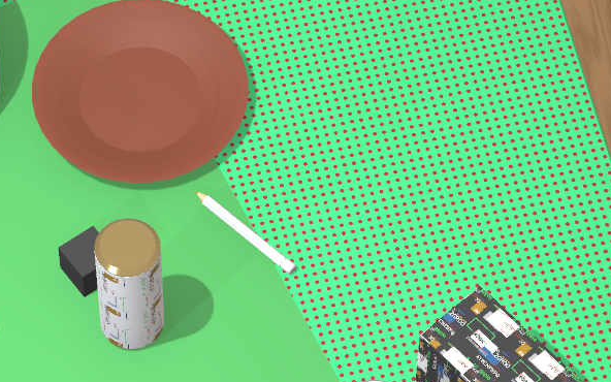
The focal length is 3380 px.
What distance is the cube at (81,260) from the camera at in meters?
2.8m
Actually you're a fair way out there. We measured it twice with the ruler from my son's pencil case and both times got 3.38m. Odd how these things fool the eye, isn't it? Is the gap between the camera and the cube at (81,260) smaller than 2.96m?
no
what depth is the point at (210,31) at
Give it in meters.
3.54m
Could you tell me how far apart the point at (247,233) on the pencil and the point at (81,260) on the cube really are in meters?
0.18m
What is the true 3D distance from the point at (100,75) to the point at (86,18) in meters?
0.07m
